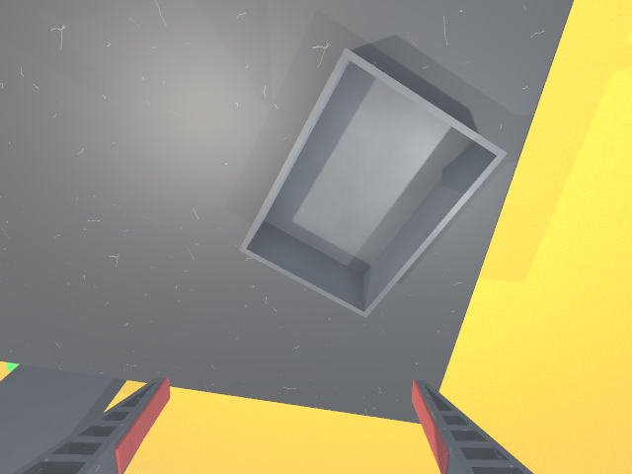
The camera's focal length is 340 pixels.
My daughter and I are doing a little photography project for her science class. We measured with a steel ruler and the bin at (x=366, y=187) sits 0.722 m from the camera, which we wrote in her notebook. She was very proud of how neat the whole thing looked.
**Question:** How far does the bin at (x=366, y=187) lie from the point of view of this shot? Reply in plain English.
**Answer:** That's 0.722 m.

